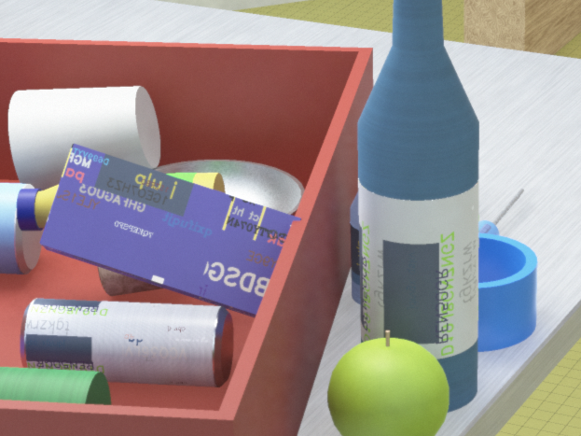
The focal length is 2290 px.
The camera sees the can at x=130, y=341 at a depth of 148 cm.
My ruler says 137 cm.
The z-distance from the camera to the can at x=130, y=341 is 137 cm.
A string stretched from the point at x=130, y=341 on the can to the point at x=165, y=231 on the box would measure 7 cm.
